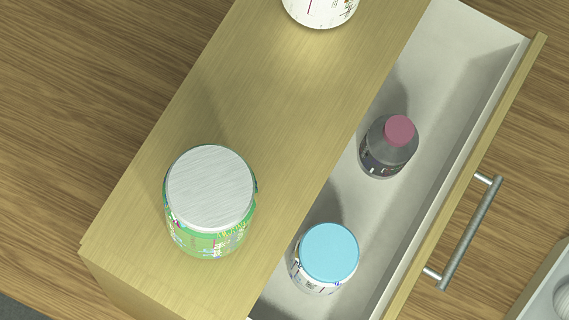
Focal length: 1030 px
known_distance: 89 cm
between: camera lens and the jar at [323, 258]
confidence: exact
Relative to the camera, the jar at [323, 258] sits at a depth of 89 cm.
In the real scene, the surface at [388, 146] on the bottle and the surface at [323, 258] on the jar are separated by 12 cm, point to point.
